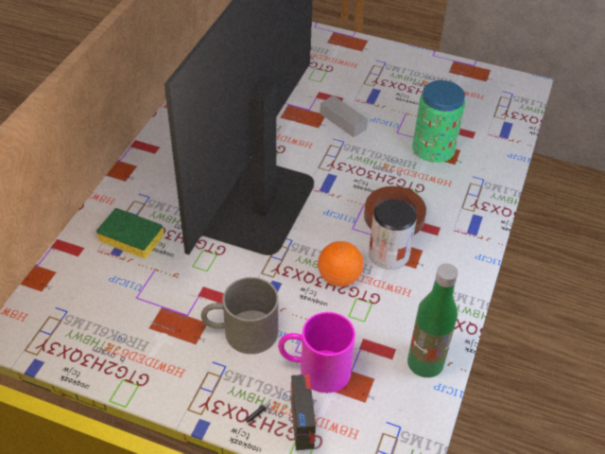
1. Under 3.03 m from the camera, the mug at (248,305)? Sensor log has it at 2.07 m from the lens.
yes
